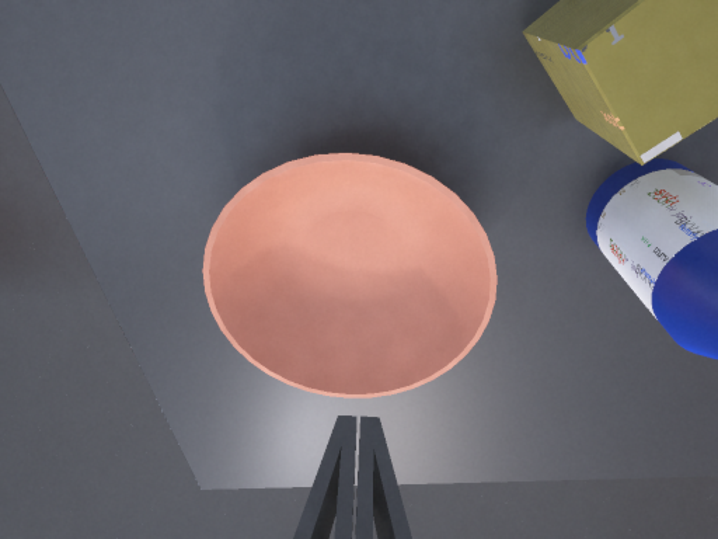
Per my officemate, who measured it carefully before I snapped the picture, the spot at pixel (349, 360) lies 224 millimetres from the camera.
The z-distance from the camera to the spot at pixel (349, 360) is 224 millimetres.
